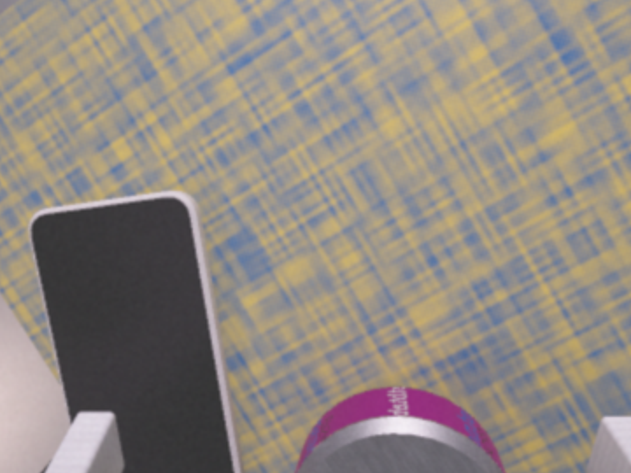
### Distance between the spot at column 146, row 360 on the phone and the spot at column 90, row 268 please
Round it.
4 centimetres.

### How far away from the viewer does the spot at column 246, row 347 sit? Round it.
23 centimetres.

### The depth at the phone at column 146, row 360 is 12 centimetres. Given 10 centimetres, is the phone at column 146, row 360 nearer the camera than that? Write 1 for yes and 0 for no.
0

